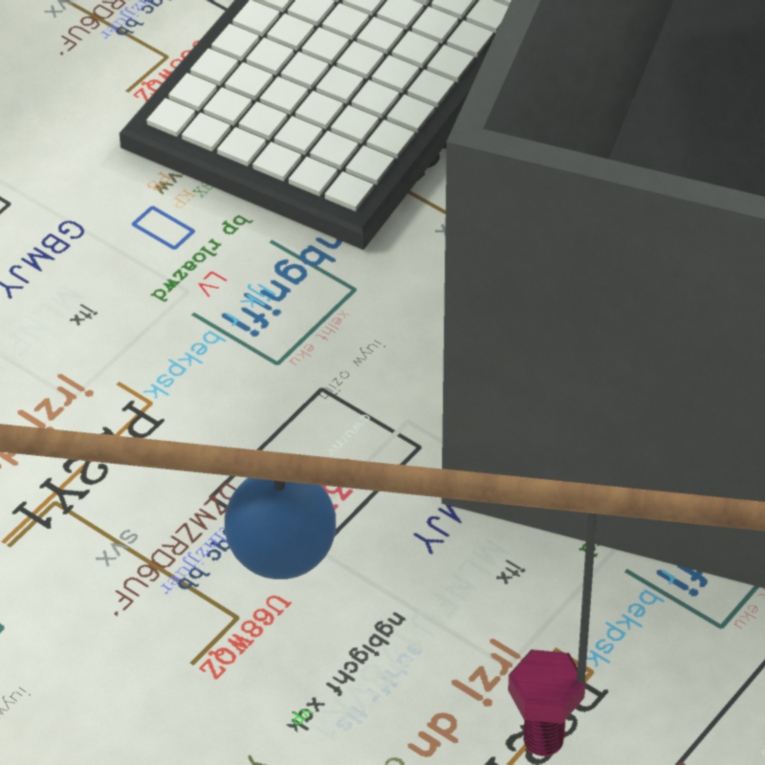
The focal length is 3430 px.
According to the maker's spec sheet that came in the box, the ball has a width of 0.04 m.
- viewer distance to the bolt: 1.3 m.
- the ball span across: 0.04 m.
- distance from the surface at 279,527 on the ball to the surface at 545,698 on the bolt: 0.14 m.
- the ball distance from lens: 1.23 m.
